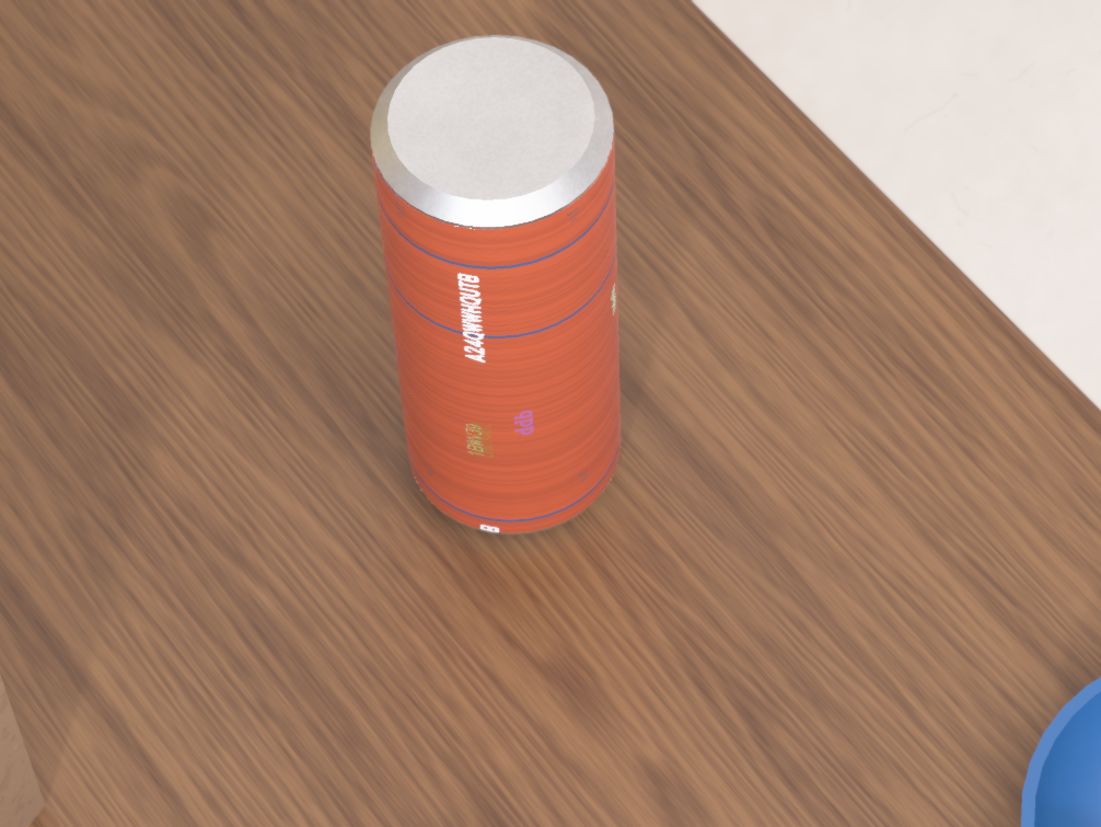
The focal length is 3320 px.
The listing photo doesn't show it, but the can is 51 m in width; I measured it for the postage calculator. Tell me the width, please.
51 m can't be right. It looks like about 51 mm.
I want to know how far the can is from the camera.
724 mm.
